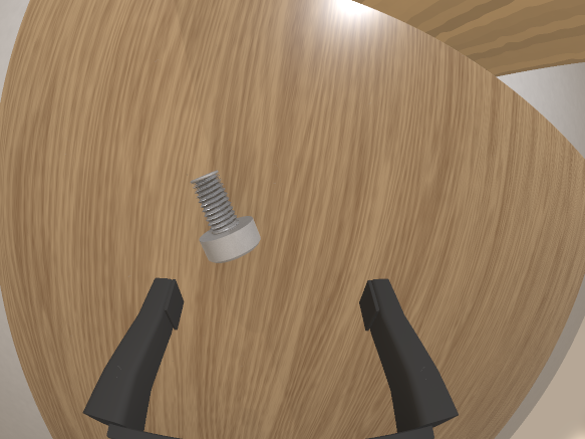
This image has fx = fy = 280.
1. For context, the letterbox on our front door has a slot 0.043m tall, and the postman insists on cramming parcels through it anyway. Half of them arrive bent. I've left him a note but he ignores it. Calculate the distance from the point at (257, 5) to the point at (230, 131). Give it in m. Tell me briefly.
Approximately 0.102m.
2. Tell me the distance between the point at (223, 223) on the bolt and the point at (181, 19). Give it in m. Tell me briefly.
Looks like 0.153m.
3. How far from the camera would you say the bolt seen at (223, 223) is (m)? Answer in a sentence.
It's 0.171m away.
